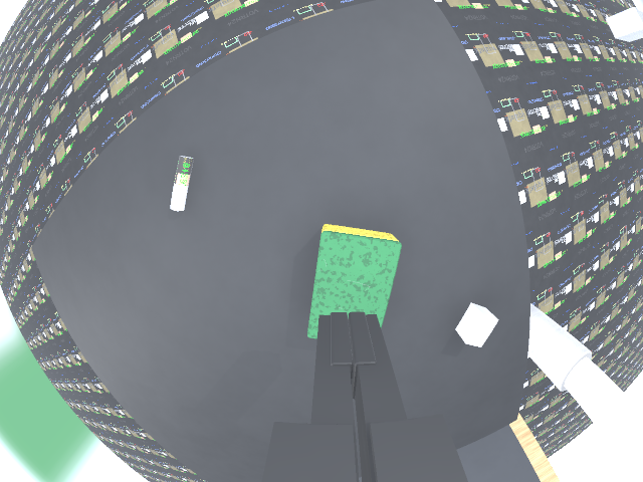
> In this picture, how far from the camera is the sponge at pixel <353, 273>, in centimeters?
~18.9 cm
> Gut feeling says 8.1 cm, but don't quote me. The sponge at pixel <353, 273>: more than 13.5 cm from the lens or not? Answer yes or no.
yes
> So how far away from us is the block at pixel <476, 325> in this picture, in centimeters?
~20.4 cm
